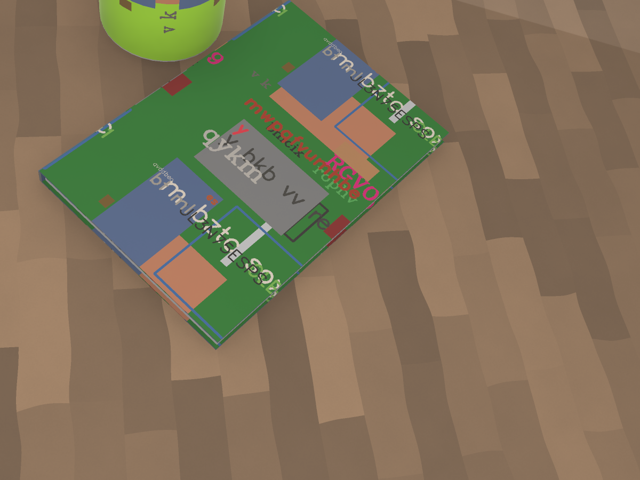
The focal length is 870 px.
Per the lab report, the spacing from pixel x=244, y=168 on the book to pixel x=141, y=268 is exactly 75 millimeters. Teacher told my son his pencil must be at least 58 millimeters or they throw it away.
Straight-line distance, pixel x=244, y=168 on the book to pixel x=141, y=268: 75 millimeters.
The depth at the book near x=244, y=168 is 431 millimeters.
